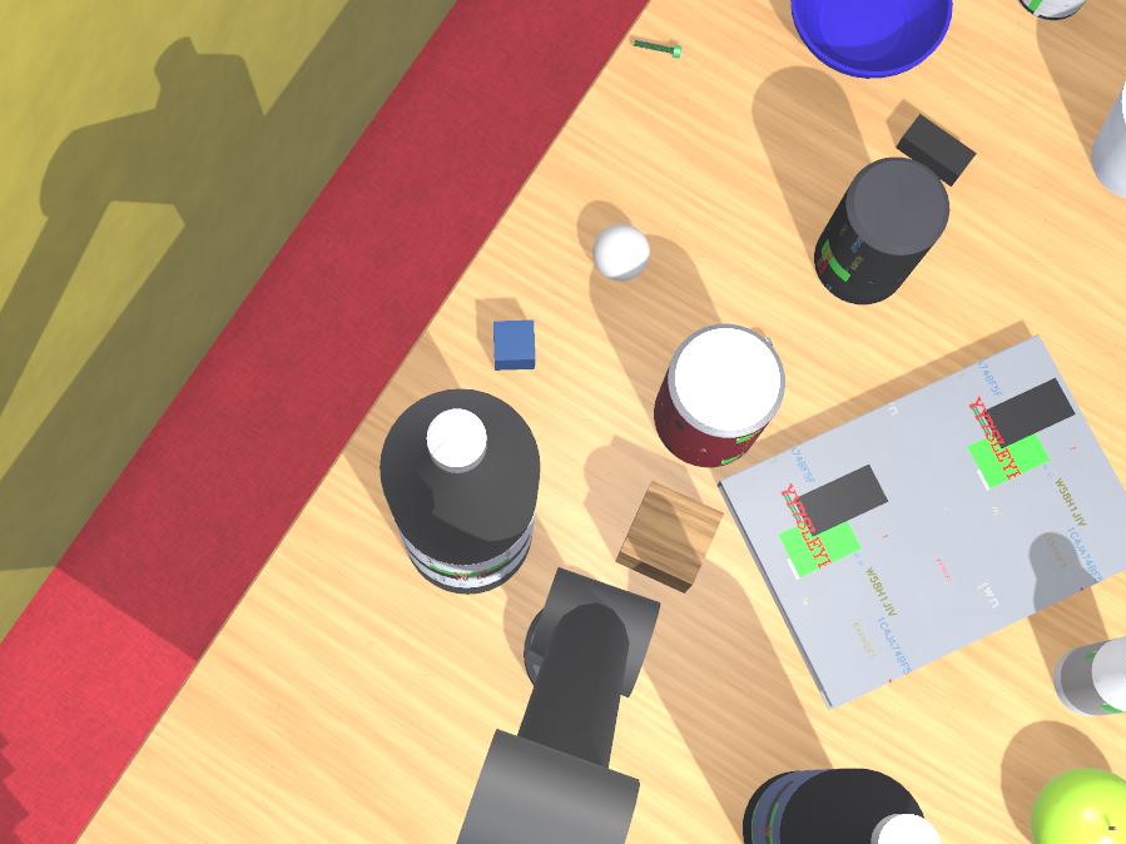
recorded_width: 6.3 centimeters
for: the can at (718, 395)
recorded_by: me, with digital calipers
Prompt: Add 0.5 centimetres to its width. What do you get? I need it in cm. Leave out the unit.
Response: 6.8

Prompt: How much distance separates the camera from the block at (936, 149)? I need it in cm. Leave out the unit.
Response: 106.3

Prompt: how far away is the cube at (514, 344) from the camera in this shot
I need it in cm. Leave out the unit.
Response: 102.9

